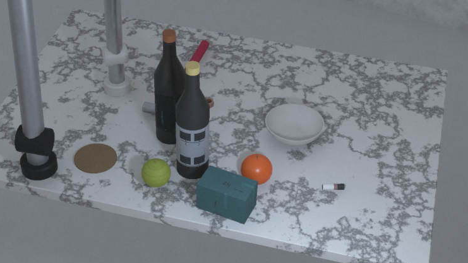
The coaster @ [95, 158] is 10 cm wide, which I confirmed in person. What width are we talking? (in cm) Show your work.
Actual size ≈ 10.0 cm (as stated)
Answer: 10.0 cm
